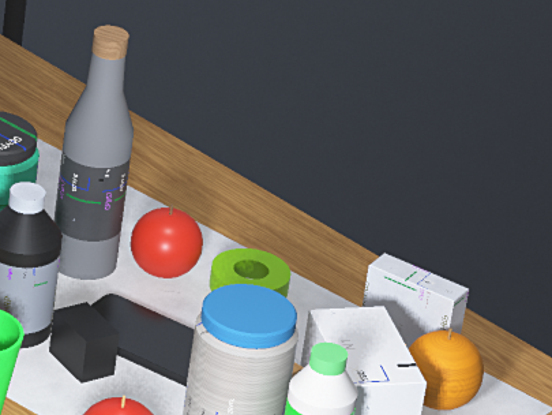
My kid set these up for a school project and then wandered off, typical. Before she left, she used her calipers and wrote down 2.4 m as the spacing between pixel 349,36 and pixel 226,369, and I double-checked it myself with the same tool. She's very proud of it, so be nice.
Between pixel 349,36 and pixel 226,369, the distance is 2.4 m.
